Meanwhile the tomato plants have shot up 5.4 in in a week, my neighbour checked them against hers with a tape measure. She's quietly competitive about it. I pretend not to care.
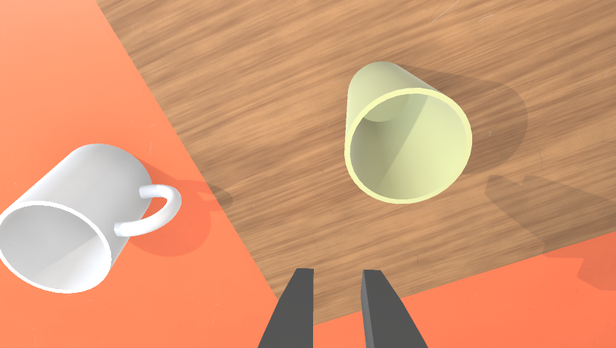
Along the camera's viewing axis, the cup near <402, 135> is 12 in out.
